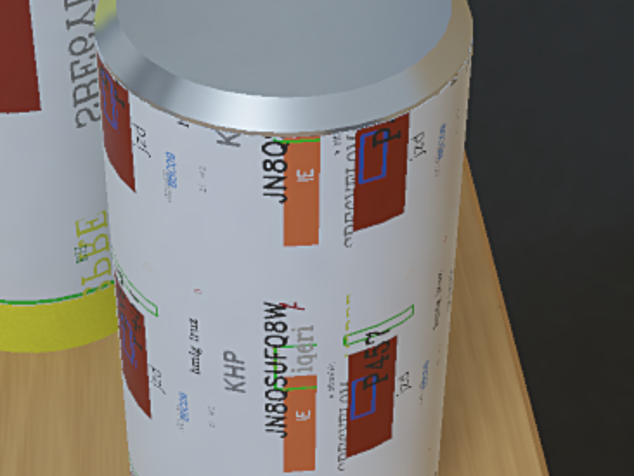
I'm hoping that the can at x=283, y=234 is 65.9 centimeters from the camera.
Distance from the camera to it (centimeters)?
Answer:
around 30.4 cm
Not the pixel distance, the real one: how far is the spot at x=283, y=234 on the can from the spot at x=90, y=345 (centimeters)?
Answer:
around 13 cm
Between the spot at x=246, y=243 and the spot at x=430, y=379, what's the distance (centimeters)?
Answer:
around 6.1 cm
